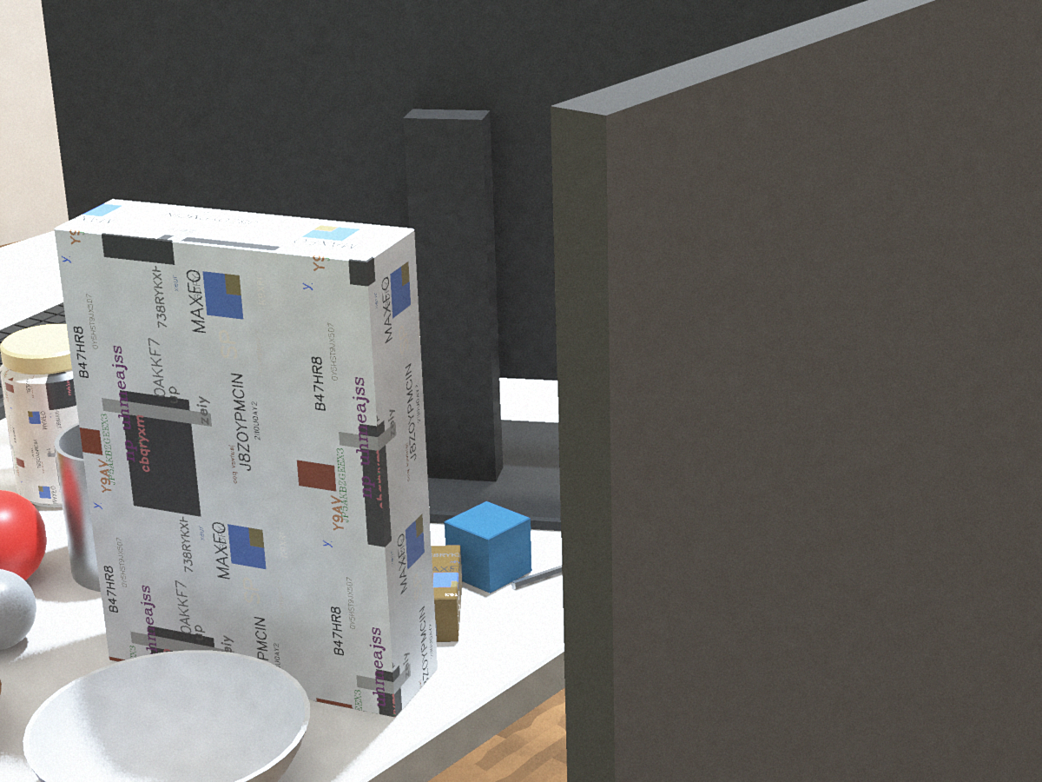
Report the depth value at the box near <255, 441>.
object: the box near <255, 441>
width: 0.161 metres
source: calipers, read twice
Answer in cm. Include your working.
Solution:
Actual span = 16.1 cm (your figure)
Opposite edges: (85, 467), (426, 449)
Apparent span = √((426 - 85)² + (467 - 449)²) = 341 px
Focal length ≈ 1910 px
Distance = focal length × actual span / apparent span = 1910 × 16.1 / 341 = 90.2 cm
